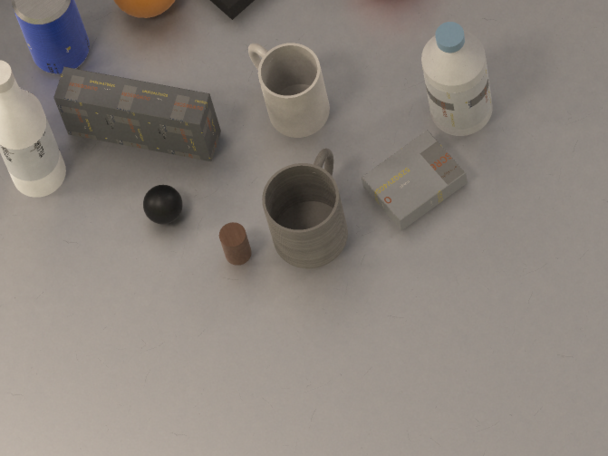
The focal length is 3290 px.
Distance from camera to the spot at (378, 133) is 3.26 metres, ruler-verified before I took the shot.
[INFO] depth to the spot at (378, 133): 3.26 metres
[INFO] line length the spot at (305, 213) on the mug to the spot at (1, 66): 0.34 metres
